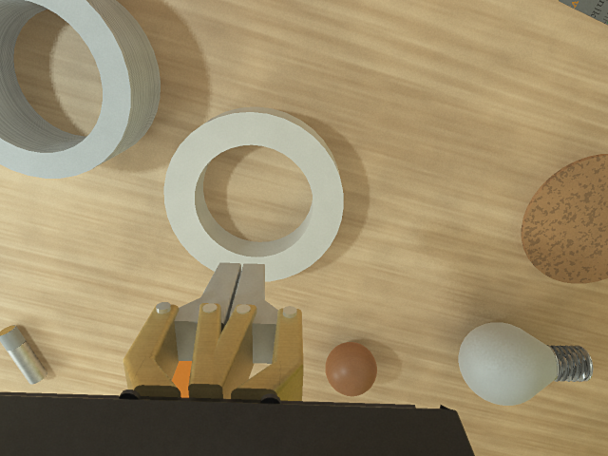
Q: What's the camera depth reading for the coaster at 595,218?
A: 0.293 metres
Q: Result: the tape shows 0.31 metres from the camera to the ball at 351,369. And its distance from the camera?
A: 0.31 metres
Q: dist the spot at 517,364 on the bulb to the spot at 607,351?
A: 0.118 metres
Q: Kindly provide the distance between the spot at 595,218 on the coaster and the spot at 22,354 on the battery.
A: 0.442 metres
